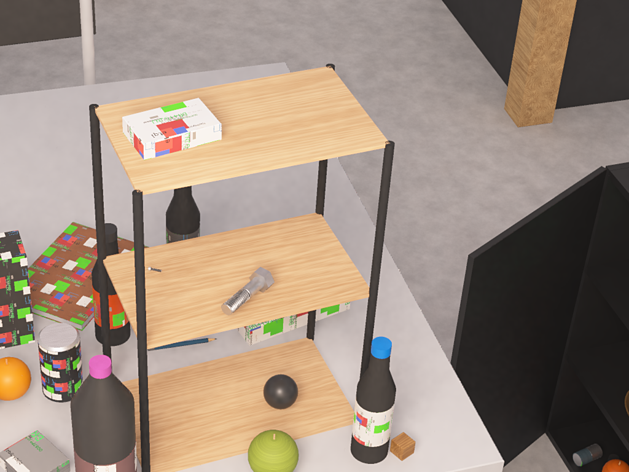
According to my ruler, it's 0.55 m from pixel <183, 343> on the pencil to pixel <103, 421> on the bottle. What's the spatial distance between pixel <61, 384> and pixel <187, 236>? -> About 0.42 m.
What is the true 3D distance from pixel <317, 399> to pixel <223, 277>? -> About 0.37 m.
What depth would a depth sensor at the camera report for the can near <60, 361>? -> About 2.49 m.
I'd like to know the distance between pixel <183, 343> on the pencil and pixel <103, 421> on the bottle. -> 0.55 m.
